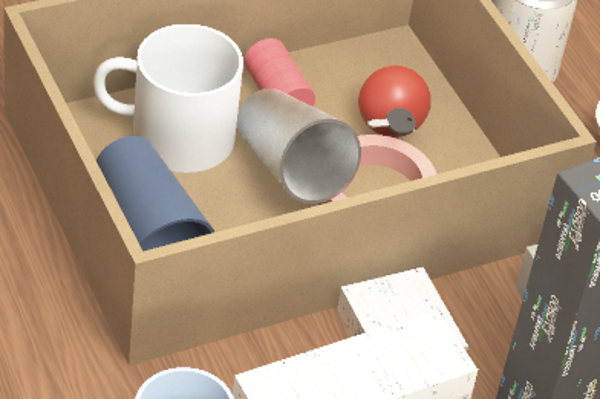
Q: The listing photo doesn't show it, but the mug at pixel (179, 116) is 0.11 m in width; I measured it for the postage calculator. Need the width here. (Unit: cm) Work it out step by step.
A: True span = 11.0 cm (from the question)
Answer: 11.0 cm
